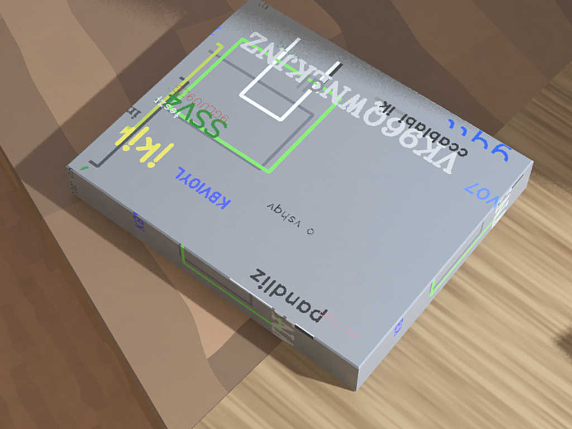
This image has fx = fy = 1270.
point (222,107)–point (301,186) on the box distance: 6.5 cm
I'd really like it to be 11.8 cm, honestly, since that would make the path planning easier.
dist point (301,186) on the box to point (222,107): 6.5 cm
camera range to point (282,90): 66.8 cm
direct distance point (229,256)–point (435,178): 11.2 cm
